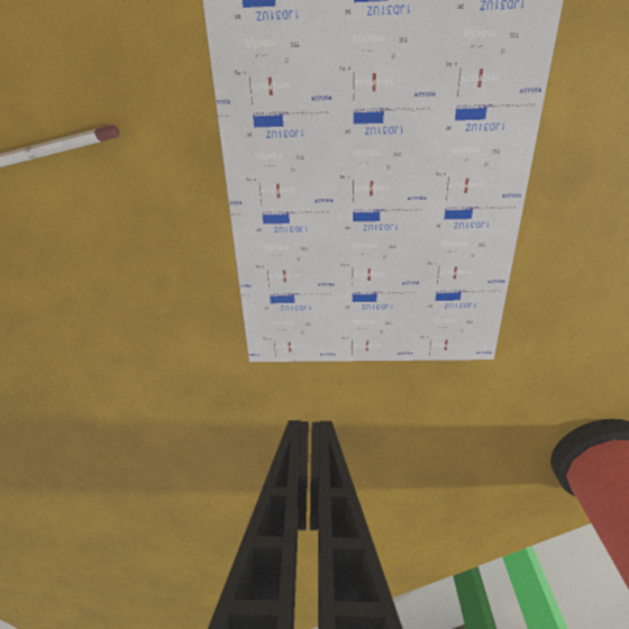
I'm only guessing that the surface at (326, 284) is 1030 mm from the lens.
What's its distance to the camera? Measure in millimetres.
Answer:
347
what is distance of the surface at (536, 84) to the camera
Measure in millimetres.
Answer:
276
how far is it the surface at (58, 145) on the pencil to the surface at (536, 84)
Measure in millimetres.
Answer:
313
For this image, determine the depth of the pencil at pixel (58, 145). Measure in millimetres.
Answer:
296
